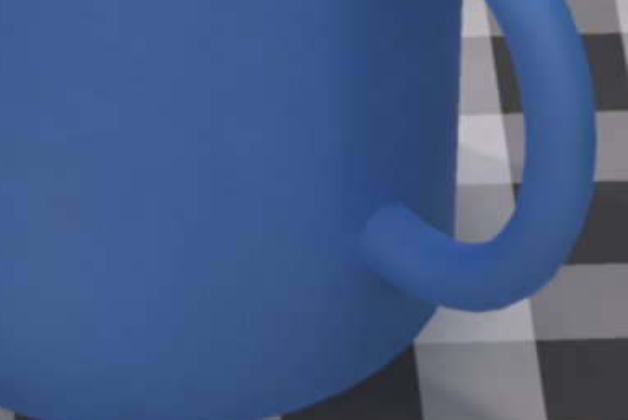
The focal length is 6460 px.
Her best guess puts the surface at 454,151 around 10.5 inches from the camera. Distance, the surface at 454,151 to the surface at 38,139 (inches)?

2.9

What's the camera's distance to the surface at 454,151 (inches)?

37.5

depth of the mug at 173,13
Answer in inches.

35.1

